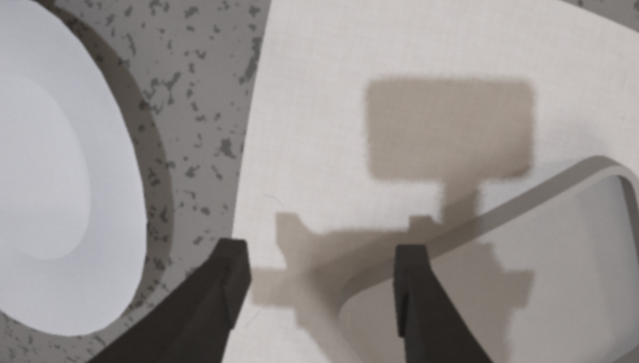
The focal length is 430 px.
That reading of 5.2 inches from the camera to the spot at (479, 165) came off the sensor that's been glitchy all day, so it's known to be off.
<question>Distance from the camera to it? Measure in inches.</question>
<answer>around 5.8 inches</answer>
